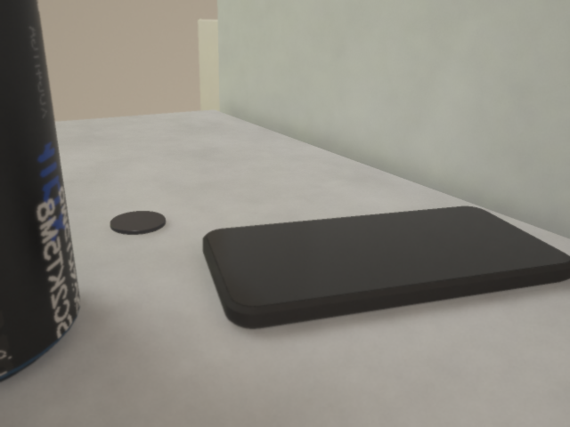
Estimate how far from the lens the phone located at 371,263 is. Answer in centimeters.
18.6
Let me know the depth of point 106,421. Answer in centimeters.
12.1
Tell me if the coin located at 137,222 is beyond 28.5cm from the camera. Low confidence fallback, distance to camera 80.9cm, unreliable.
no
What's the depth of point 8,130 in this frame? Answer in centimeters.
11.6
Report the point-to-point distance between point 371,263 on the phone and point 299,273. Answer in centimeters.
2.9
